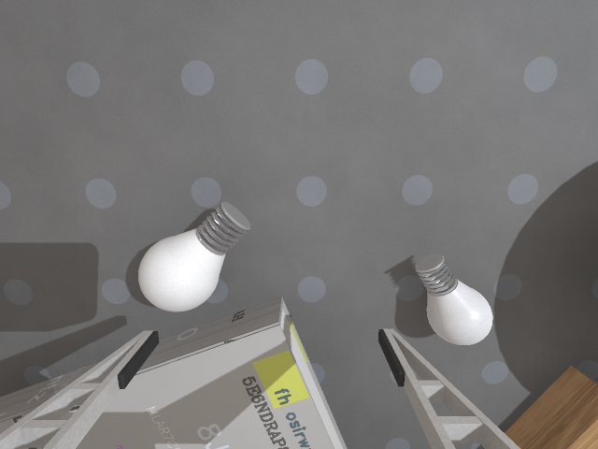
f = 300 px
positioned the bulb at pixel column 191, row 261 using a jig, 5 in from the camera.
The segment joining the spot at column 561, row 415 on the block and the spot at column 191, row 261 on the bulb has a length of 8 in.
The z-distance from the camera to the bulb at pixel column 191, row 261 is 5 in.
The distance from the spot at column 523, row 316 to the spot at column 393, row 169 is 4 in.
